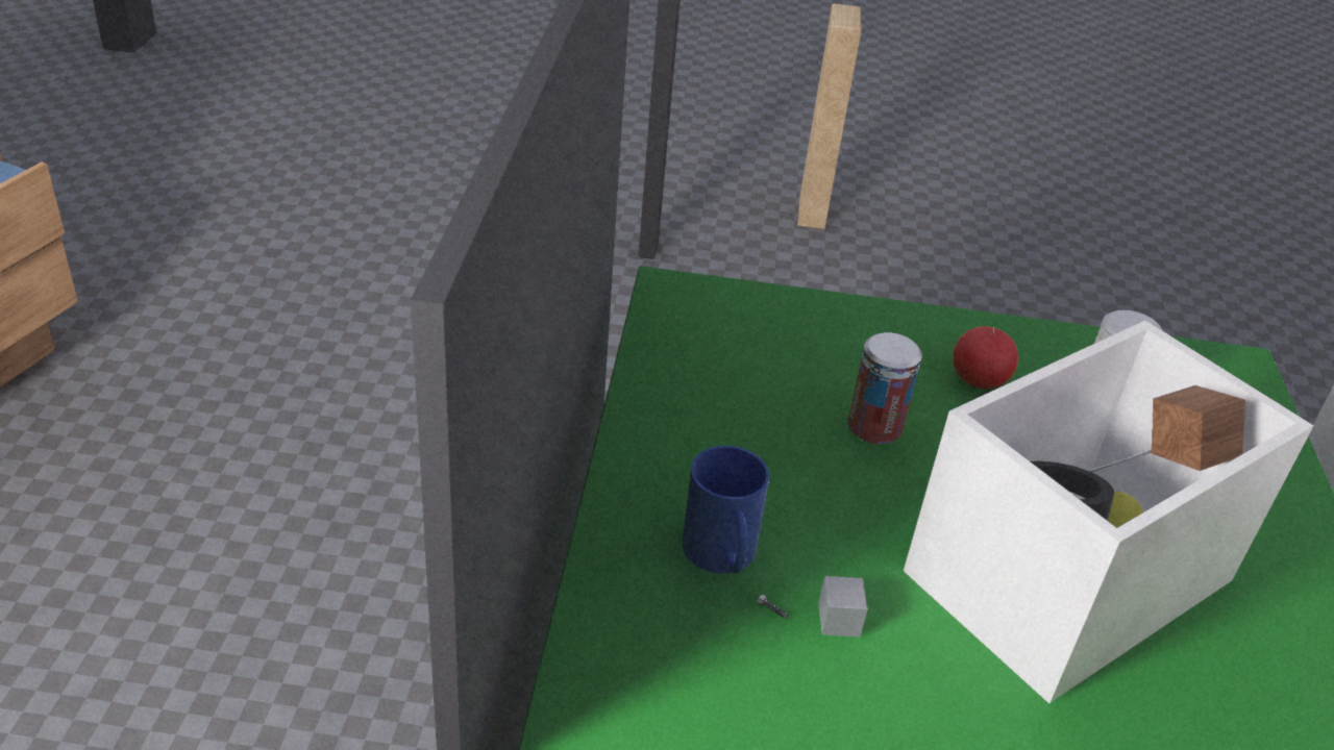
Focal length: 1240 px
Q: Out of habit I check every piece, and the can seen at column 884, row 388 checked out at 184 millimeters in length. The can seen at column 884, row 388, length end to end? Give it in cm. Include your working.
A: True size = 18.4 cm (given)
Answer: 18.4 cm
